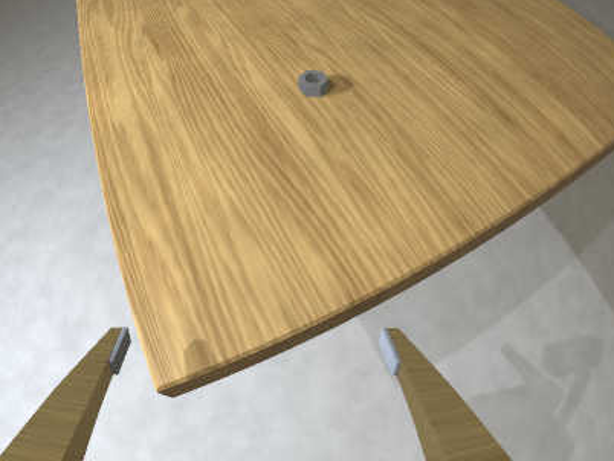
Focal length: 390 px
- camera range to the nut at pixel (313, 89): 26.1 cm.
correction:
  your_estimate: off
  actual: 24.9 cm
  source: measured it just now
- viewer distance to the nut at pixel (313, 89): 24.9 cm.
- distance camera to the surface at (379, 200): 21.2 cm.
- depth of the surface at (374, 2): 33.2 cm.
